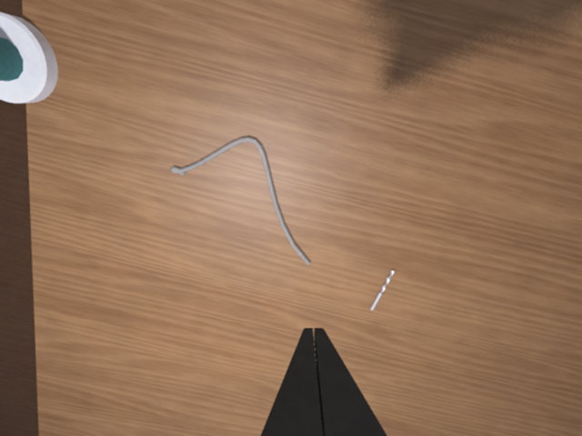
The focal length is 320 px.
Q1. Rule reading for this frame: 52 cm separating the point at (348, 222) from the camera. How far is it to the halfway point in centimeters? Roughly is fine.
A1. 26

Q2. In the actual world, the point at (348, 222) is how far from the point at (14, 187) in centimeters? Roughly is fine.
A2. 194

